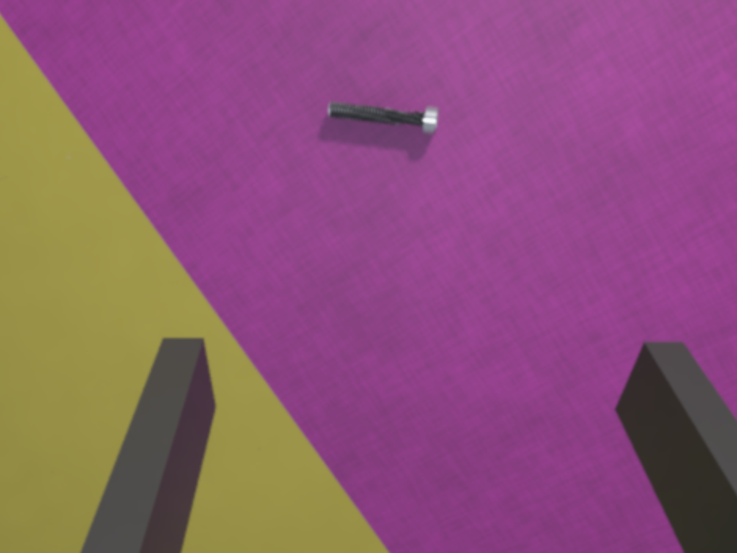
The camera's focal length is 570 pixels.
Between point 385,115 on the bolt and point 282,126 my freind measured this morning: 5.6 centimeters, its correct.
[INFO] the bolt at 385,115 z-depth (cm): 27.8
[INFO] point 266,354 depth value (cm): 33.1
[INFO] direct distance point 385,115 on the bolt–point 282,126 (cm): 5.6
